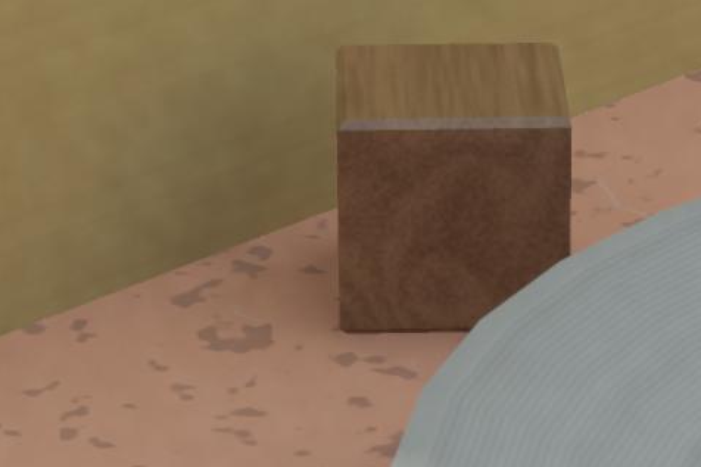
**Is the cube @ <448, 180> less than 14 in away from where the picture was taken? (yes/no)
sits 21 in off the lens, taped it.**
no

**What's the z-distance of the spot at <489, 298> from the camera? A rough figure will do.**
21 in

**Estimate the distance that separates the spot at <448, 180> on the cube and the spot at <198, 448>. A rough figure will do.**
2 in

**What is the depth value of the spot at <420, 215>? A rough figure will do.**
21 in

